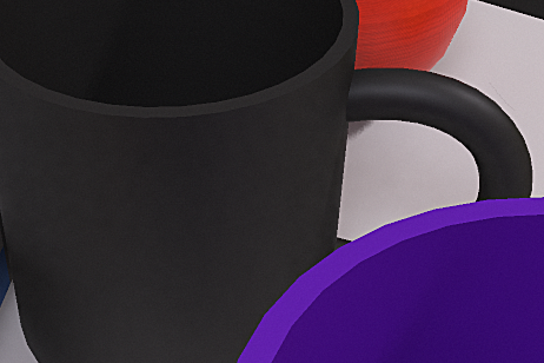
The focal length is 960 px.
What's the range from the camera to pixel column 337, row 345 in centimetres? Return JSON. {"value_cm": 11}
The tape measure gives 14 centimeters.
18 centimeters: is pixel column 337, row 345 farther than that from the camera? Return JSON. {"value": false}
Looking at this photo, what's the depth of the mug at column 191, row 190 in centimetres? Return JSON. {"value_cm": 21}
